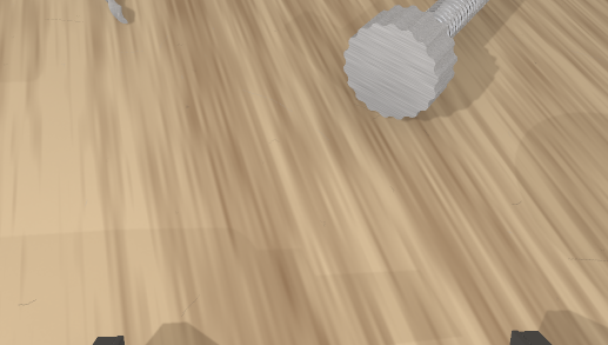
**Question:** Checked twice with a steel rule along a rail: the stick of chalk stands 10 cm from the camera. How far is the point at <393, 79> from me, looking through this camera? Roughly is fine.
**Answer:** Somewhere near 18 cm.

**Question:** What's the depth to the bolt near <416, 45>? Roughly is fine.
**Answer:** About 16 cm.

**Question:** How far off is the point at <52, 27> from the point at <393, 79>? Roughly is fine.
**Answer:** About 15 cm apart.

